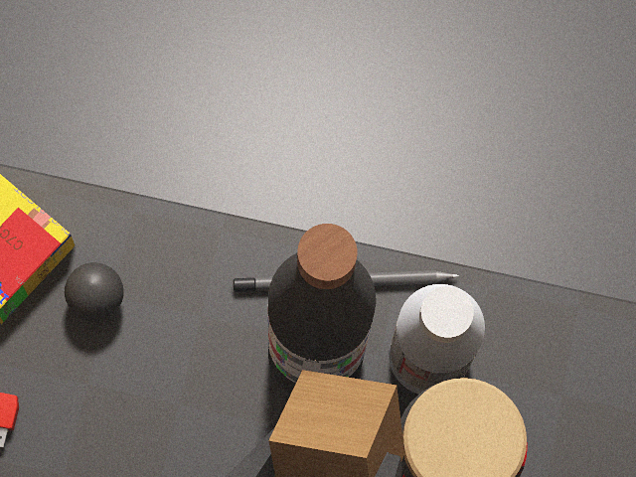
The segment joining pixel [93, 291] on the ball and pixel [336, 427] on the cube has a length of 25.3 cm.
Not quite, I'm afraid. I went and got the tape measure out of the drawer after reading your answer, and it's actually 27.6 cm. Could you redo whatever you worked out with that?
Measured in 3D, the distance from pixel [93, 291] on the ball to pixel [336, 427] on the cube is 27.6 cm.
